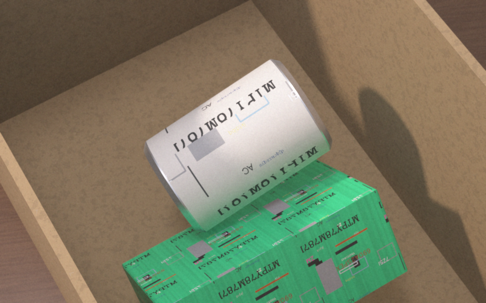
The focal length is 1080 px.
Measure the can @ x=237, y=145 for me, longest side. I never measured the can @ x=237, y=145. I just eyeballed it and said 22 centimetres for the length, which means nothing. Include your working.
Depth ≈ 69.7 cm
Edges: (167, 192), (308, 99)
Size in pixels = √((308 − 167)² + (192 − 99)²) = 169 px
True size = depth × size in pixels ÷ focal length = 69.7 × 169 ÷ 1080 = 10.9 cm
